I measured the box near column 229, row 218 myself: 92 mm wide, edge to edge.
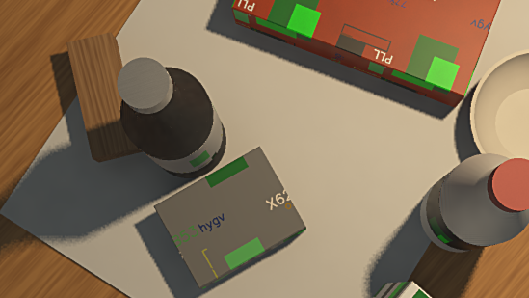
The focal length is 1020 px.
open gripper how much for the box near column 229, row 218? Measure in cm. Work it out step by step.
Real span = 9.2 cm (from the question)
Answer: 9.2 cm
